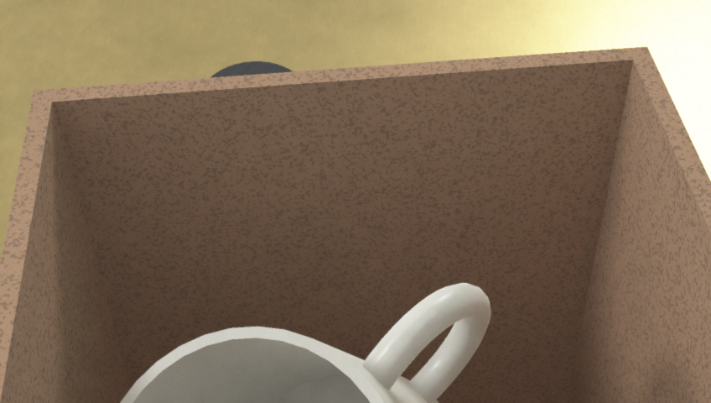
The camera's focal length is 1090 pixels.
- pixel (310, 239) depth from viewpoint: 400 millimeters
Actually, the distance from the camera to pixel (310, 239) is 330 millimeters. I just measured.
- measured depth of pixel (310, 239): 330 millimeters
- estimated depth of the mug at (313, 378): 309 millimeters
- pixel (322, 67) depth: 591 millimeters
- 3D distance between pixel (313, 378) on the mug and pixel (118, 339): 79 millimeters
